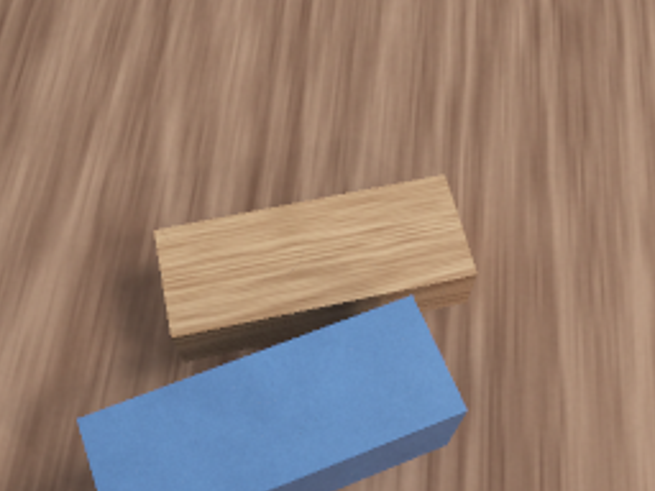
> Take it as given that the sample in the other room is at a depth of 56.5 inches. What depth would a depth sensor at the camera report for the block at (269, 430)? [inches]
8 inches
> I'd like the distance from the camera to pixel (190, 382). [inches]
8.3 inches
